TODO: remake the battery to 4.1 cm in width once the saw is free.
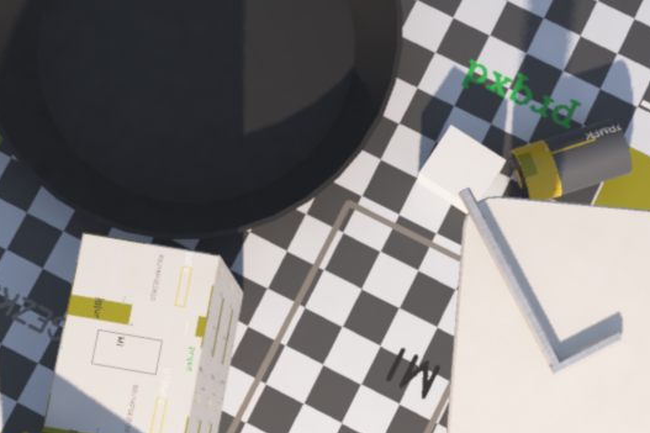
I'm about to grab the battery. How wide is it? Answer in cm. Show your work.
Depth ≈ 88.3 cm
Edge pixels: (562, 133), (580, 187)
Size in the image = √((580 - 562)² + (187 - 133)²) = 57 px
Focal length ≈ 1580 px
True size = depth · size in the image / focal length = 88.3 · 57 / 1580 = 3.2 cm
